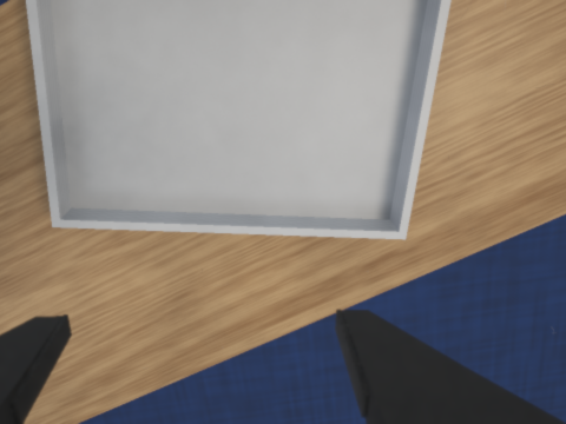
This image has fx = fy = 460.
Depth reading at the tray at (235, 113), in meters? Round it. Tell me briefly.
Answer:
0.26 meters from the camera.
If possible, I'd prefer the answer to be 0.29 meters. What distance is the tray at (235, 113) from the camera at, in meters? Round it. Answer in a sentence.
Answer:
It's 0.26 meters away.
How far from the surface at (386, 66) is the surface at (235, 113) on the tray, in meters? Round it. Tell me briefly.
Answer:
Somewhere around 0.09 meters.
